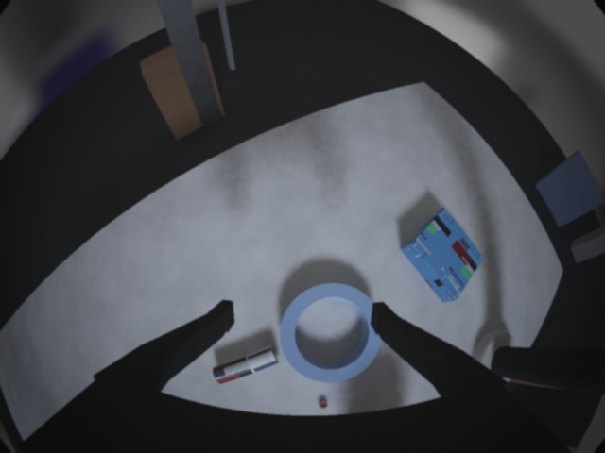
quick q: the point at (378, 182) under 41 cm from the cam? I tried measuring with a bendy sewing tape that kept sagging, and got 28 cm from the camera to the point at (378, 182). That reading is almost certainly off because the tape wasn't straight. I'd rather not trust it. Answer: yep
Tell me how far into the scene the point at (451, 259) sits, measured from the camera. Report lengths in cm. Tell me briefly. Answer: Close to 23.6 cm.
